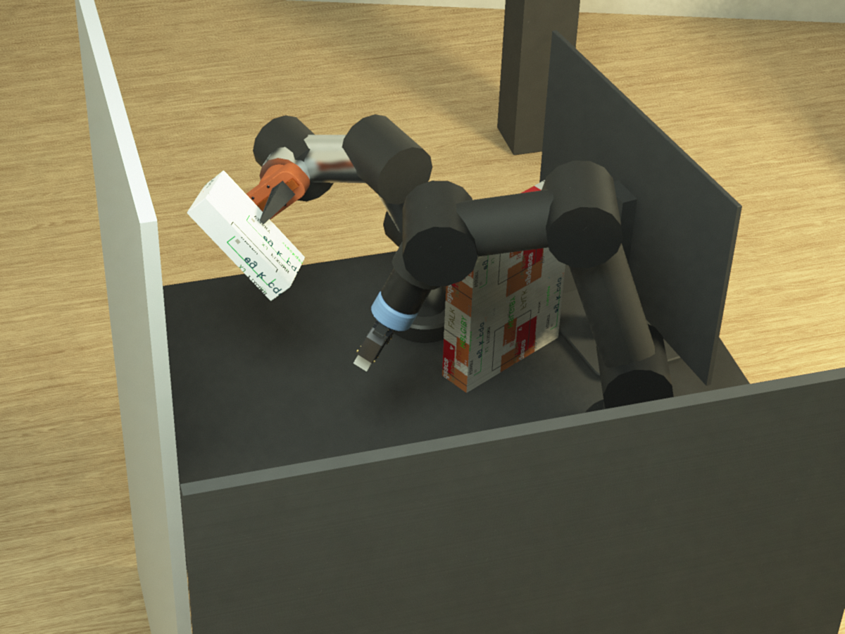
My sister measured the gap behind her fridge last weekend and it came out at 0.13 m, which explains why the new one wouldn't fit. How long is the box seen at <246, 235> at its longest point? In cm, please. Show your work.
Depth ≈ 244.8 cm
Endpoints: (202, 189), (291, 283)
Span in pixels = sqrt((291 - 202)^2 + (283 - 189)^2) = 129 px
Focal length ≈ 1720 px
Actual span = depth * span in pixels / focal length = 244.8 * 129 / 1720 = 18.4 cm
